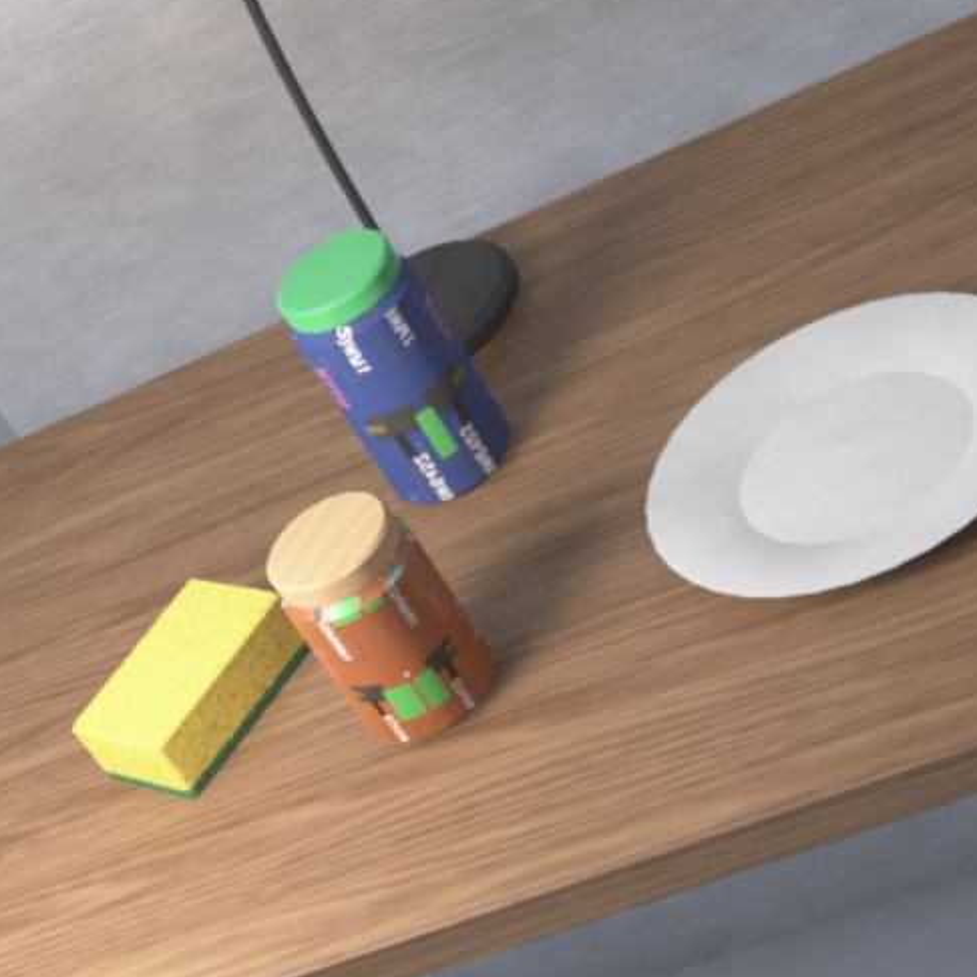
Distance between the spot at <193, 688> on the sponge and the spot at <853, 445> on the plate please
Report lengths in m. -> roughly 0.34m
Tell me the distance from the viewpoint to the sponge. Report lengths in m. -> roughly 1.39m
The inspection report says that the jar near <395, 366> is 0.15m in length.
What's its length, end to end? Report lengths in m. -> 0.15m
